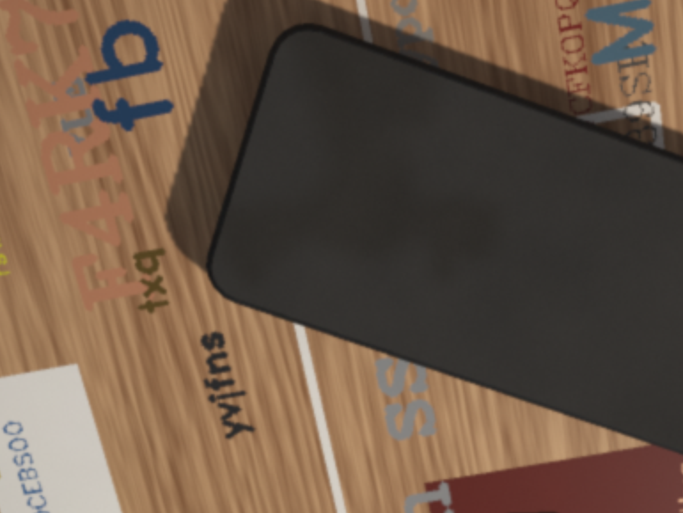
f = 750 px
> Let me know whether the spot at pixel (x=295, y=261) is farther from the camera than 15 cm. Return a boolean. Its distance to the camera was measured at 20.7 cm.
true
